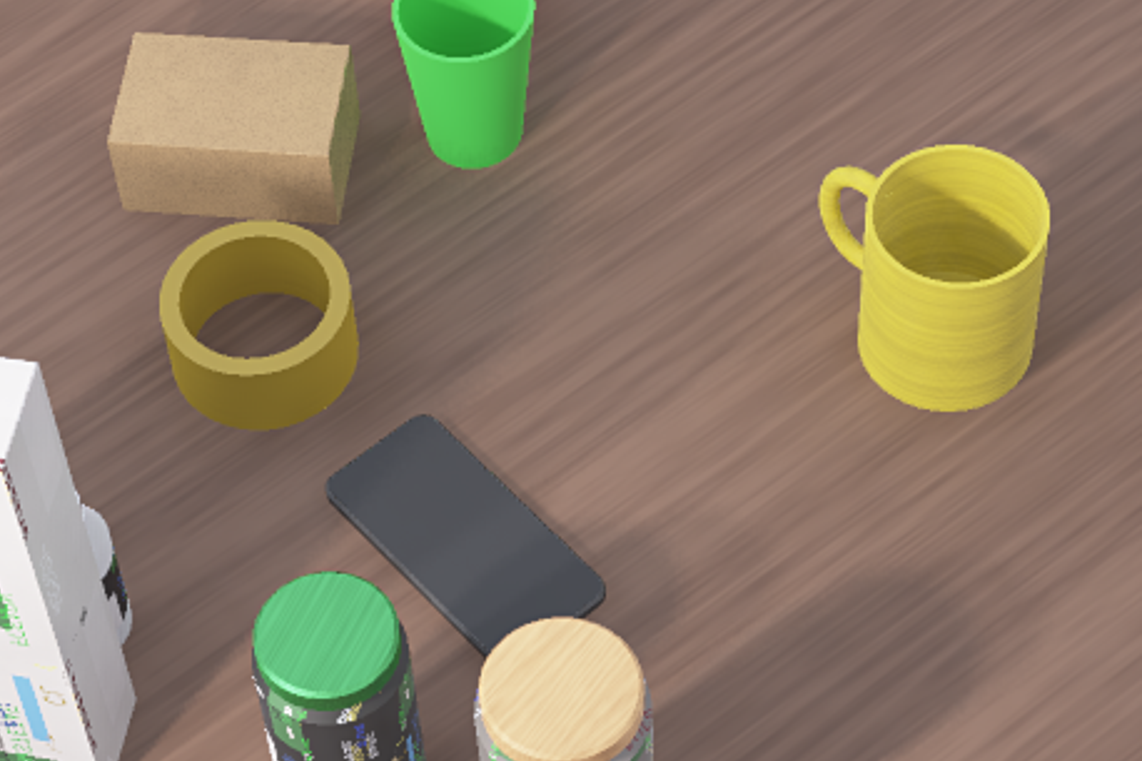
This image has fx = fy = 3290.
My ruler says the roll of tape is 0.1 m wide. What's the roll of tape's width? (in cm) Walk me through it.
Real span ~ 10.0 cm, as given
There's nothing to calculate: the width is 10.0 cm.
